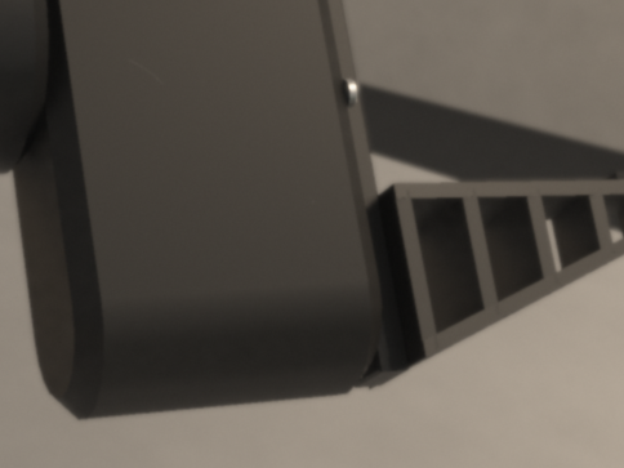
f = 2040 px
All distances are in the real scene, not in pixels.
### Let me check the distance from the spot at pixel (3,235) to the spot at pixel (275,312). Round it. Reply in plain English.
Roughly 40 cm in a straight line.

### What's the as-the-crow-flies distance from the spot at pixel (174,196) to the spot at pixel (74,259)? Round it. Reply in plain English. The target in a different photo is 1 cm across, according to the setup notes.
It's about 2 cm.

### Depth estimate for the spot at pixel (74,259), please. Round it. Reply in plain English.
Depth: 32 cm.

